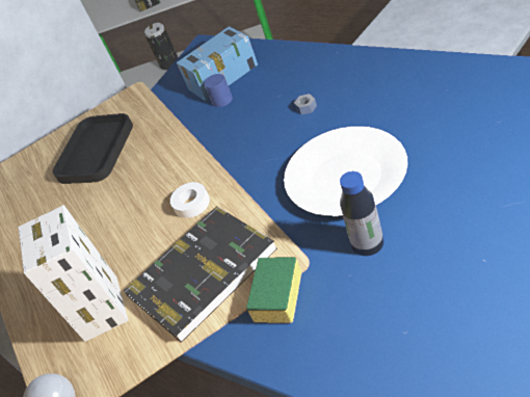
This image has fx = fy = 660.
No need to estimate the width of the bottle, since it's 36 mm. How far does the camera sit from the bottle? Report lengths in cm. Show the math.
Actual size ≈ 3.6 cm, as given
Opposite edges: (343, 217), (377, 209)
Size in the image = √((377 − 343)² + (217 − 209)²) = 35 px
Distance = focal length × actual size / size in the image = 660 × 3.6 / 35 = 67.9 cm
